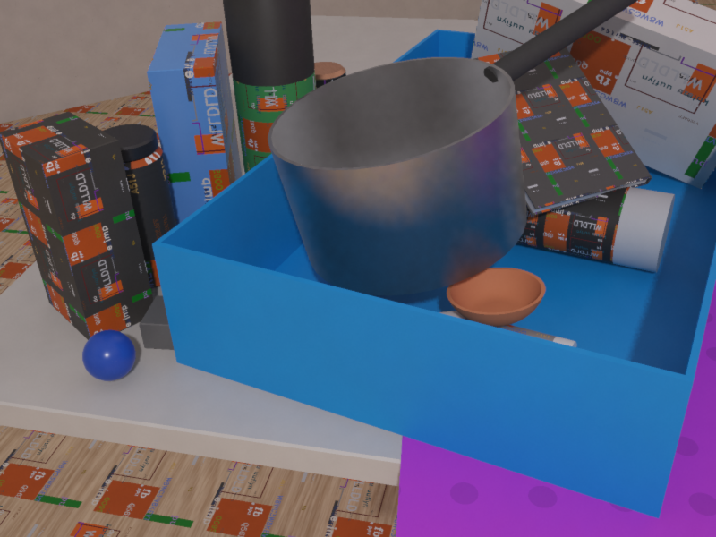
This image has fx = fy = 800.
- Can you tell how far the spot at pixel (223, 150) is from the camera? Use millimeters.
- The camera sees the spot at pixel (223, 150) at a depth of 781 mm.
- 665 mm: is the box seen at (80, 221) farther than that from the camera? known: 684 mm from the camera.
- yes
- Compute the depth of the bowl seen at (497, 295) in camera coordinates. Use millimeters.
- The z-distance from the camera to the bowl seen at (497, 295) is 688 mm.
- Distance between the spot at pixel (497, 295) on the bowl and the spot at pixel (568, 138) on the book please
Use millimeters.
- The direct distance between the spot at pixel (497, 295) on the bowl and the spot at pixel (568, 138) on the book works out to 212 mm.
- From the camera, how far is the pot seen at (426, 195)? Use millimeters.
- The camera sees the pot seen at (426, 195) at a depth of 593 mm.
